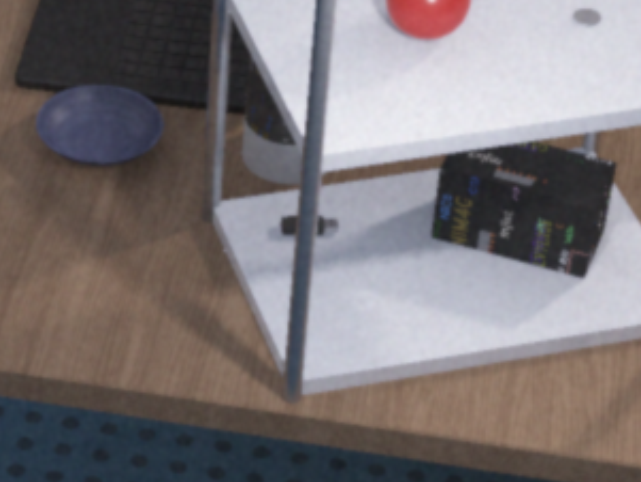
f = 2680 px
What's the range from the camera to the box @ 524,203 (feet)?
6.8 feet
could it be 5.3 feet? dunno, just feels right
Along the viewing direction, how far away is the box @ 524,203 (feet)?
6.8 feet
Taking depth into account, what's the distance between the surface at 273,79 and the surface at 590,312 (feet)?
1.1 feet
